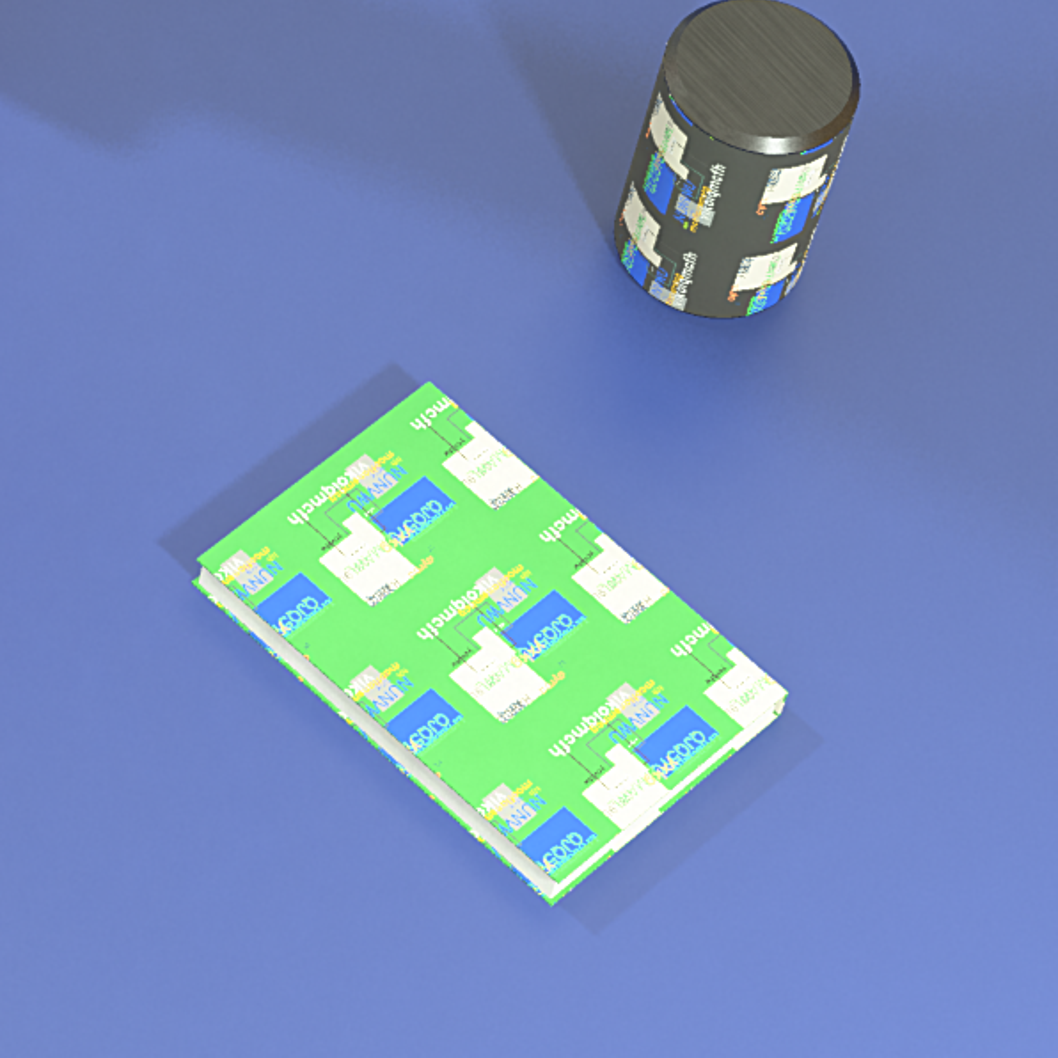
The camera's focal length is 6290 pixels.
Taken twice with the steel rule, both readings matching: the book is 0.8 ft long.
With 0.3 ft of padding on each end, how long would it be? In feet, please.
1.4 ft
